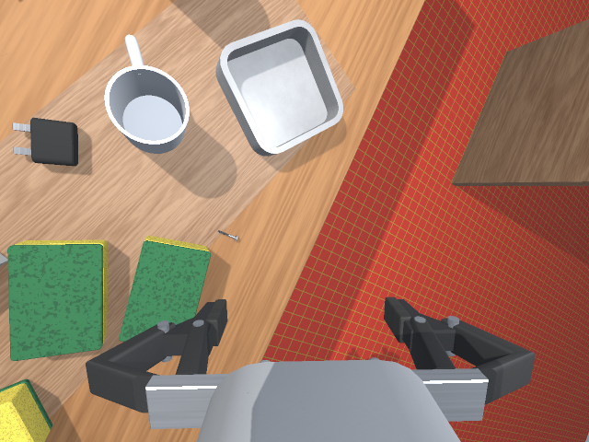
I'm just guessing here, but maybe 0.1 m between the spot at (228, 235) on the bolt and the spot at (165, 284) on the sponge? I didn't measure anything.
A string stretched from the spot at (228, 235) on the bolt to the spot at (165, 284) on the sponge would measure 0.09 m.
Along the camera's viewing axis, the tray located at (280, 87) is 0.37 m out.
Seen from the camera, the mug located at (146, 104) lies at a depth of 0.31 m.
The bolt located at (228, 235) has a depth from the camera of 0.36 m.
